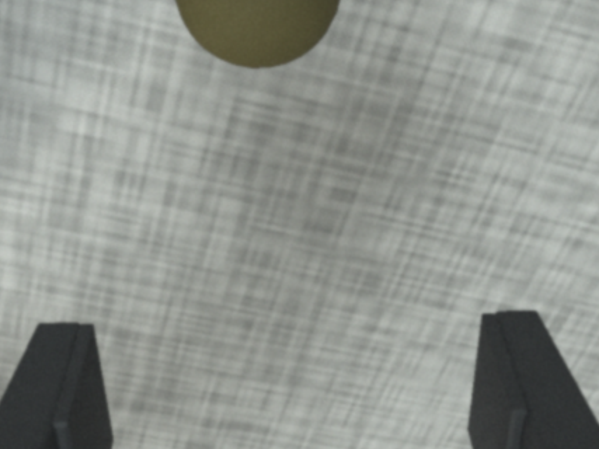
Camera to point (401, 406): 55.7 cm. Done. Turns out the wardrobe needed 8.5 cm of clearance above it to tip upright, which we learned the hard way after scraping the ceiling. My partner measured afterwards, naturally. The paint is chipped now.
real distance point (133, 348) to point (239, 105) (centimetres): 17.6
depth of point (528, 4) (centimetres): 40.1
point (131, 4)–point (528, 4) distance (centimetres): 18.2
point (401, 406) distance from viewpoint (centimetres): 55.7
